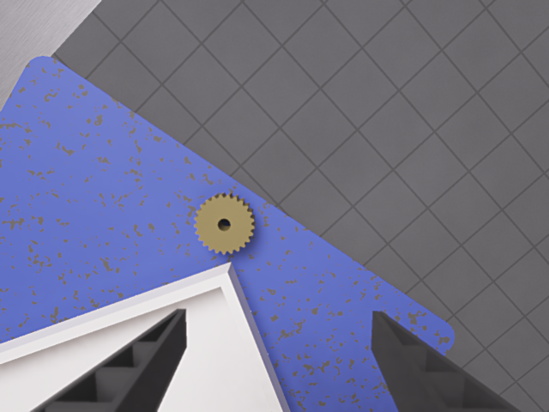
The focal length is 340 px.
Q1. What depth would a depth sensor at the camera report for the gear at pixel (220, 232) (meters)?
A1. 0.18 metres.

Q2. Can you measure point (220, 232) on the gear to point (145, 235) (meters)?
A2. 0.046 metres.

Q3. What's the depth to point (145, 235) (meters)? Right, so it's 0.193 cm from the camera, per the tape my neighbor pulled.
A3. 0.193 cm can't be right. It looks like about 0.193 metres.

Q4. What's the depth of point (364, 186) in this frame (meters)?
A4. 0.192 metres.

